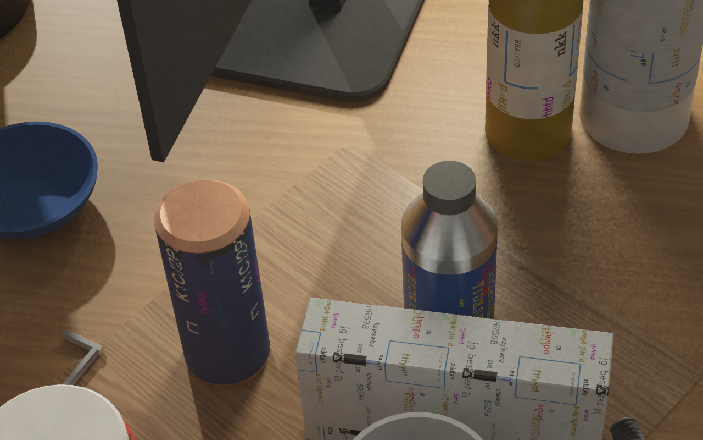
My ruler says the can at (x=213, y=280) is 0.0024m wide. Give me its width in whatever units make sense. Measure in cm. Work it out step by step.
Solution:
0.0024m can't be right, so I'll go by the picture.
Depth ≈ 84.7 cm
Opposite edges: (170, 292), (259, 272)
Size in pixels = sqrt((259 - 170)^2 + (292 - 272)^2) = 91 px
Focal length ≈ 1490 px
Real size = depth * size in pixels / focal length = 84.7 * 91 / 1490 = 5.2 cm
